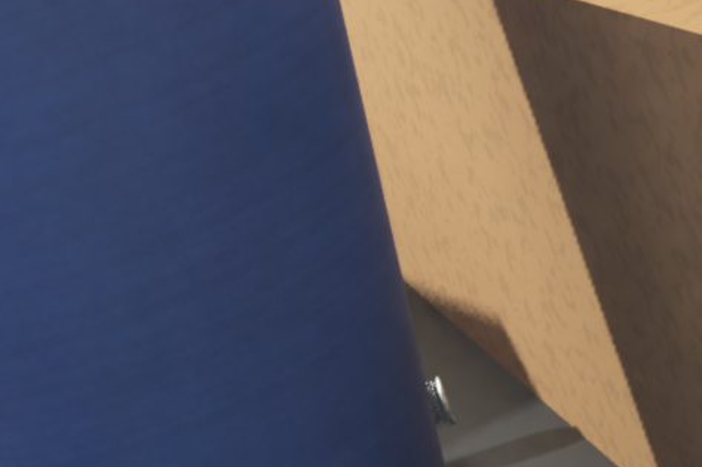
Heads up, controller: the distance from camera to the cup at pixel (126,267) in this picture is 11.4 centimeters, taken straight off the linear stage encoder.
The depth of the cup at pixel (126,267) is 11.4 centimeters.
